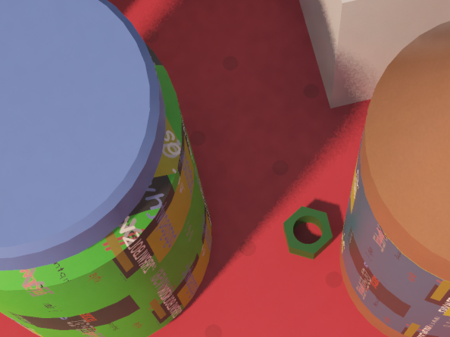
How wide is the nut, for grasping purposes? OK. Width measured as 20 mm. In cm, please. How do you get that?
Real size = 2.0 cm (from the question)
No estimate is needed, so the answer is 2.0 cm.
